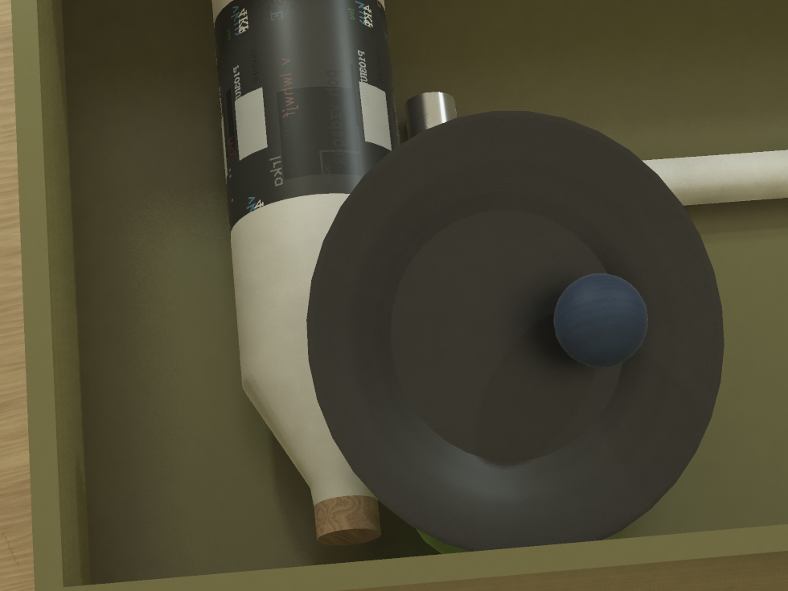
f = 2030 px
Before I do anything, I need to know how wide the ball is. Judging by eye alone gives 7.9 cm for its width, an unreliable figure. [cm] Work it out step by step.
Depth ≈ 91.1 cm
Opposite edges: (553, 320), (647, 320)
Size in the image = 647 − 553 = 94 px
Real size = depth × size in the image / focal length = 91.1 × 94 / 2030 = 4.2 cm
